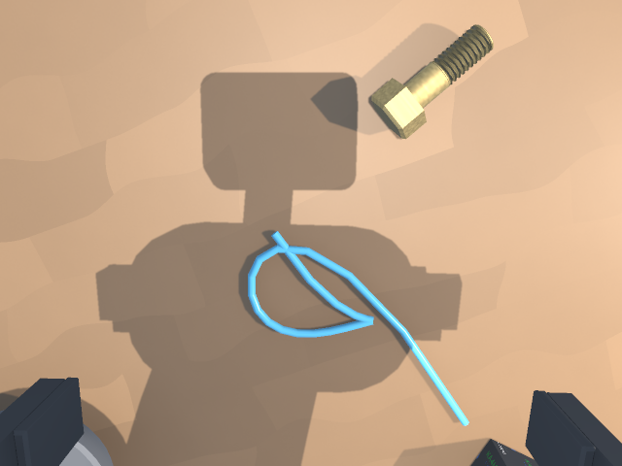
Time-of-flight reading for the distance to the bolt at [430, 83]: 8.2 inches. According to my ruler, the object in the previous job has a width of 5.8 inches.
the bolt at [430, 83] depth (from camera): 8.2 inches.
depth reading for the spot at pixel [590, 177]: 9.4 inches.
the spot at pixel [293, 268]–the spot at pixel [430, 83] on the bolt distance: 4.8 inches.
